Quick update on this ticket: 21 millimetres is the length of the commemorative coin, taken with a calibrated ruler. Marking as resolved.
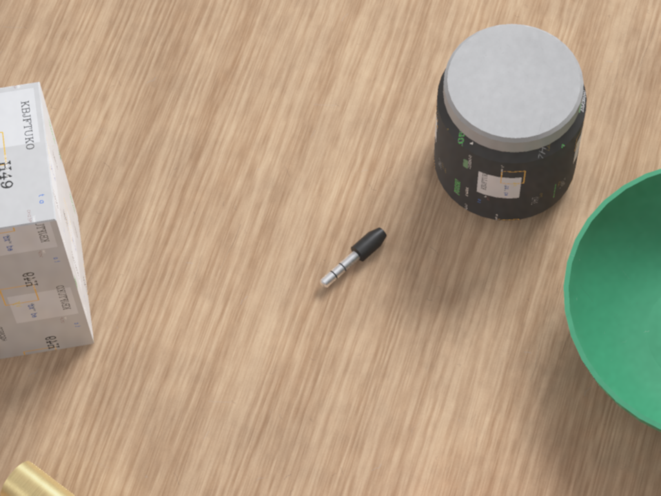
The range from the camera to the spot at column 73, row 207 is 1222 millimetres.
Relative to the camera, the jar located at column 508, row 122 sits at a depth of 1158 millimetres.
